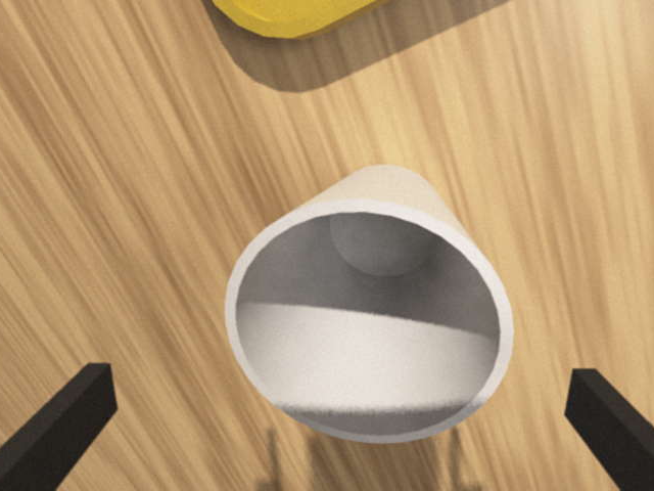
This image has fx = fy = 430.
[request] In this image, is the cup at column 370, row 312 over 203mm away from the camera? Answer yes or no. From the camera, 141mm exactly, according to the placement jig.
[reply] No.
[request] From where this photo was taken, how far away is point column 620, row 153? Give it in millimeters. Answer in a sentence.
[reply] The camera depth at point column 620, row 153 is 129mm.
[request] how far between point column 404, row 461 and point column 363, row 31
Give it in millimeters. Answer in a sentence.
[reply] A string stretched from point column 404, row 461 to point column 363, row 31 would measure 180mm.
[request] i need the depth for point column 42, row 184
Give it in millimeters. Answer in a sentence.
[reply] Measured from the camera, point column 42, row 184 is 175mm away.
